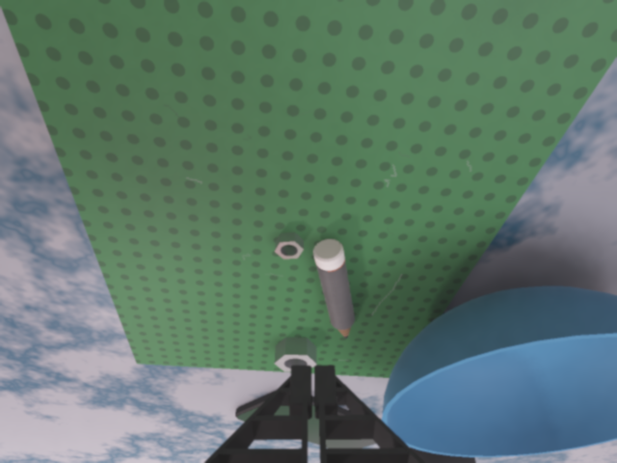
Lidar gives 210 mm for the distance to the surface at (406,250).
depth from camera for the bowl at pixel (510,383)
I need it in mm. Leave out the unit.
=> 293
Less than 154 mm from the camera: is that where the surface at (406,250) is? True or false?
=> false
